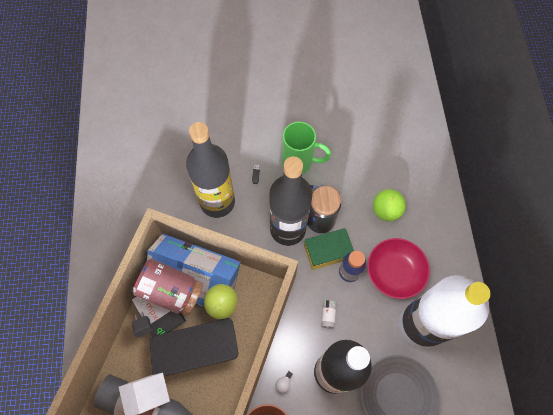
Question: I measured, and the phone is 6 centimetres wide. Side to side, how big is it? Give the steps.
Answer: Actual span = 6.0 cm (given)
So the width is 6.0 cm.
